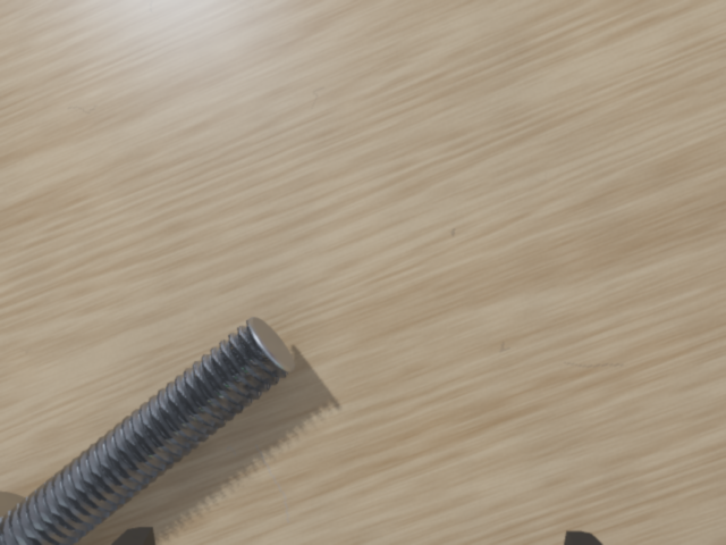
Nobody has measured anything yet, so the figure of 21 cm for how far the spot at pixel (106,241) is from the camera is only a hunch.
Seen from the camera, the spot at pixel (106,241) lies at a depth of 20.6 cm.
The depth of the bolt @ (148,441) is 17.6 cm.
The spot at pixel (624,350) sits 18.9 cm from the camera.
